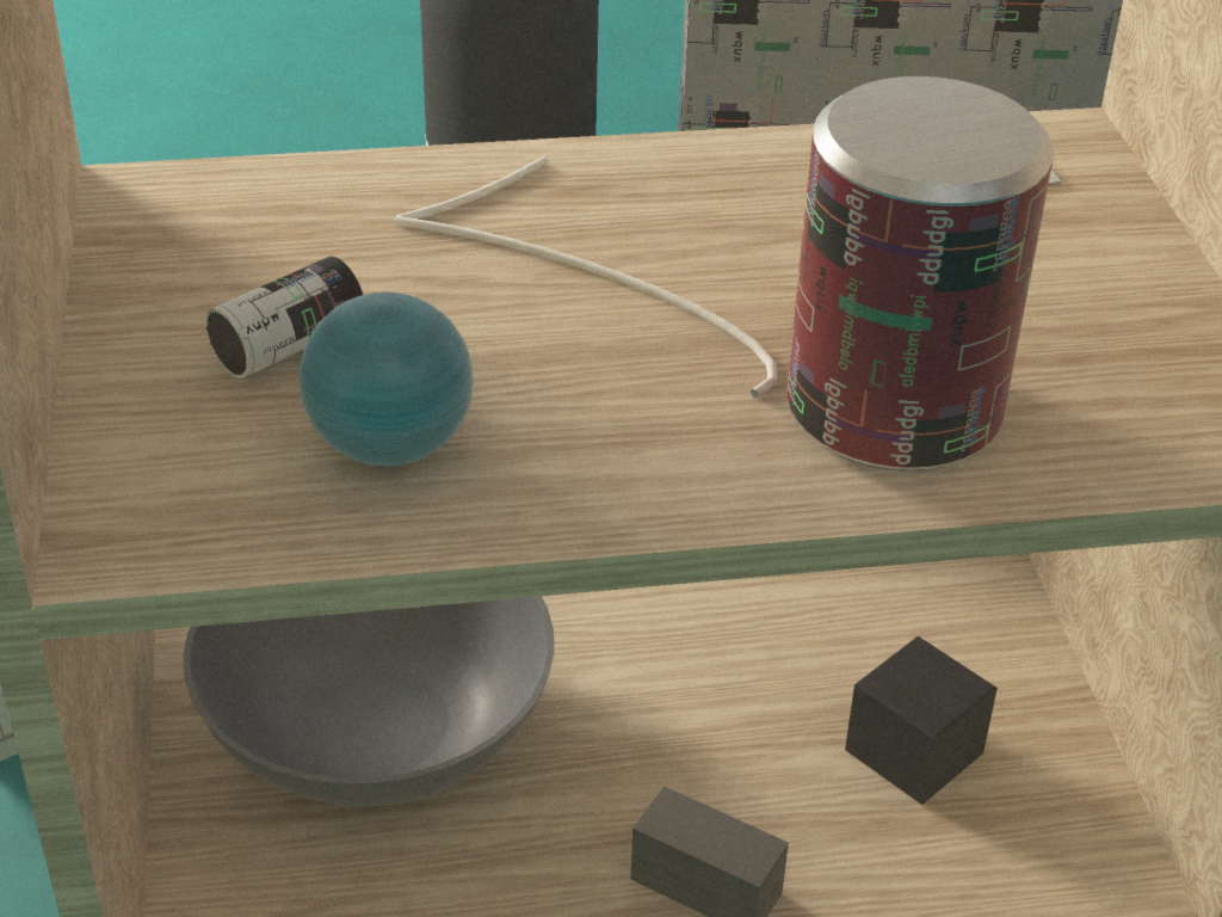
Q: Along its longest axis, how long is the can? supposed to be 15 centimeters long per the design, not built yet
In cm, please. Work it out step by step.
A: Distance from the camera: about 62.9 cm
Opposite edges: (886, 468), (942, 78)
Size in the image = sqrt((942 - 886)^2 + (468 - 78)^2) = 394 px
Focal length: about 1950 px
Real size = distance from the camera * size in the image / focal length = 62.9 * 394 / 1950 = 12.7 cm
